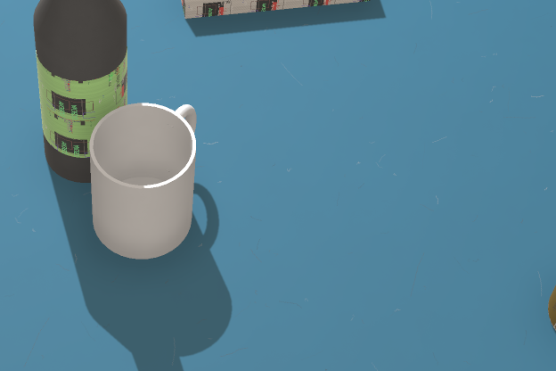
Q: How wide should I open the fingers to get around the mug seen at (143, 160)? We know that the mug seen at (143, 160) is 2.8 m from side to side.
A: 2.8 m can't be right. It looks like about 0.085 m.
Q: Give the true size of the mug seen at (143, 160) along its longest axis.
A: roughly 0.138 m
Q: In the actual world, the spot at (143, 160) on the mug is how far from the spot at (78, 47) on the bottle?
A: roughly 0.168 m
